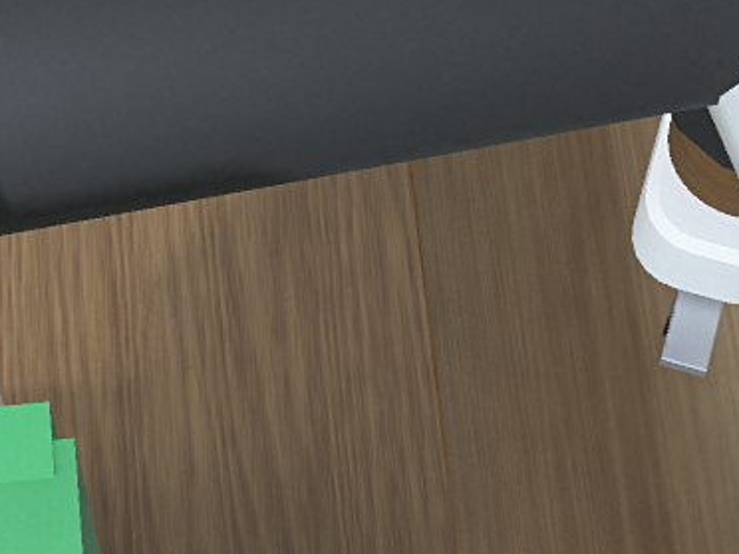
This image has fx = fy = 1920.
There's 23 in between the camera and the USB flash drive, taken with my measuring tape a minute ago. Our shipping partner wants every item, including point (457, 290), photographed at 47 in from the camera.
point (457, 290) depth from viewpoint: 61.4 in
